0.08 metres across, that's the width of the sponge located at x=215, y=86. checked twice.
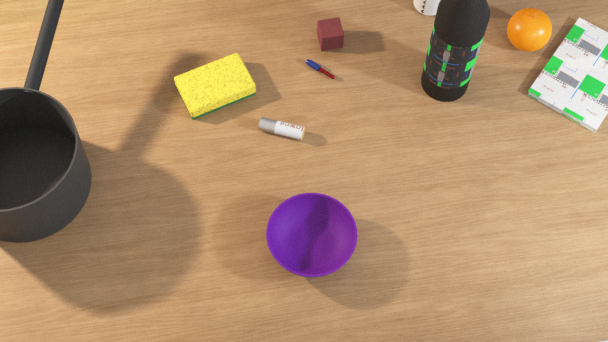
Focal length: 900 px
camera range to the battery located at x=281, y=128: 1.46 metres.
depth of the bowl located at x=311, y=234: 1.39 metres.
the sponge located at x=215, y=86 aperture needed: 0.08 metres.
